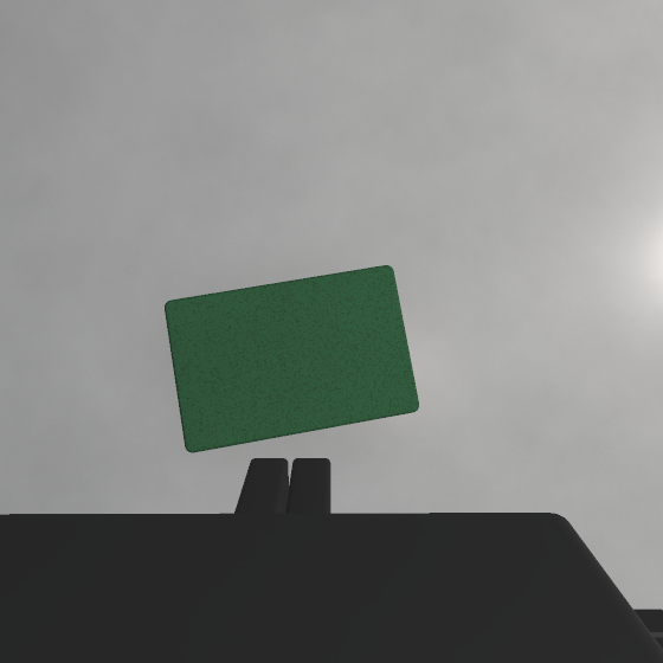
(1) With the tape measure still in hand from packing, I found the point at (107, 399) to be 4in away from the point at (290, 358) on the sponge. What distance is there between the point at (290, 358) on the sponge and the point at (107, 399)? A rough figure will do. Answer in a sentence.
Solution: I get 4in.
